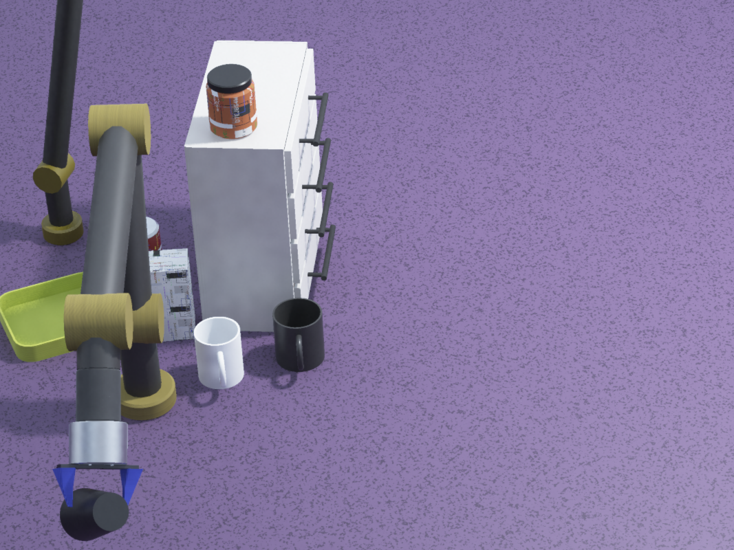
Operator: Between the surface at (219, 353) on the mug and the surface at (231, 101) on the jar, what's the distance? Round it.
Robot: 0.4 m.
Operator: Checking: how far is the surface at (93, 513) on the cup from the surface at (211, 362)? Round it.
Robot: 0.6 m.
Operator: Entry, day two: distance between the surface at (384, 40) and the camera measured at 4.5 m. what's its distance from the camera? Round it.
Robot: 4.5 m.
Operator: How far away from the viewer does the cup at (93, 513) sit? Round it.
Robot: 3 m.
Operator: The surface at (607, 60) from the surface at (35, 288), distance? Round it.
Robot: 1.3 m.
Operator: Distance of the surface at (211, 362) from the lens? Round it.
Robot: 3.6 m.
